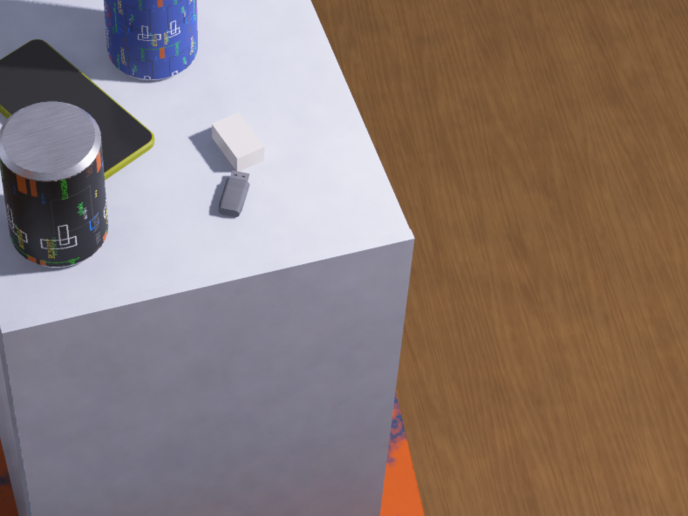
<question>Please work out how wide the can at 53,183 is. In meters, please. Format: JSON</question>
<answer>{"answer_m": 0.07}</answer>
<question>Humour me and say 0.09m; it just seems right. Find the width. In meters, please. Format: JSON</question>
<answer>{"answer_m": 0.07}</answer>
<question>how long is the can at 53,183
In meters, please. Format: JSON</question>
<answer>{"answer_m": 0.13}</answer>
